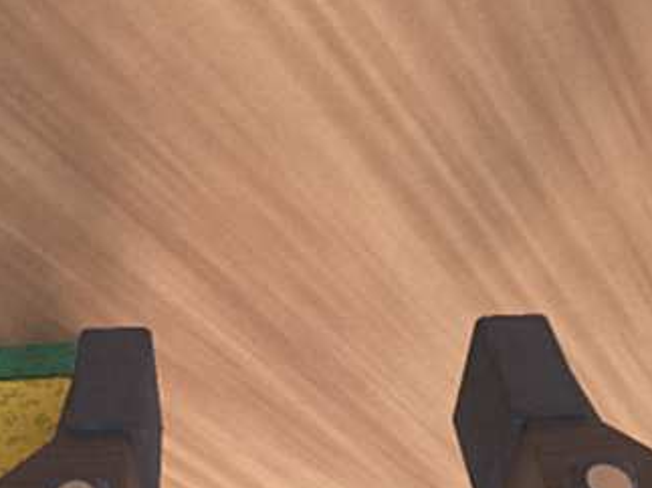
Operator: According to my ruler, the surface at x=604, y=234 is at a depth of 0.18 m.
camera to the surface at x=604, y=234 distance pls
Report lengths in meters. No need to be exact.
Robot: 0.18 m
